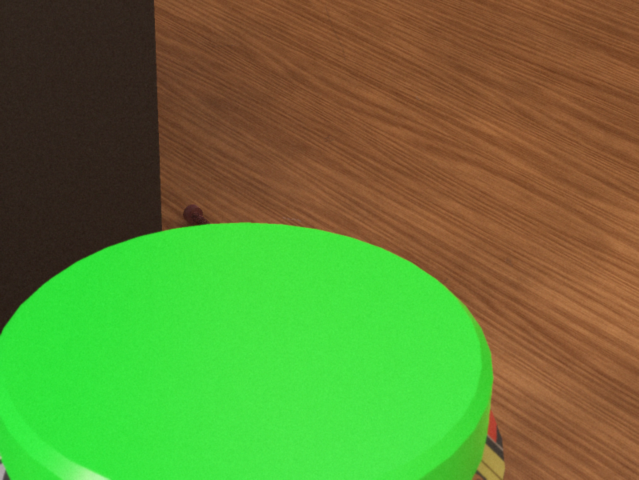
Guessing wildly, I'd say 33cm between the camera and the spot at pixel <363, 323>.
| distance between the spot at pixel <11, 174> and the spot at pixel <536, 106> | 26cm. |
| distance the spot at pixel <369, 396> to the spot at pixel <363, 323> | 2cm. |
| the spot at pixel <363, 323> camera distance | 24cm. |
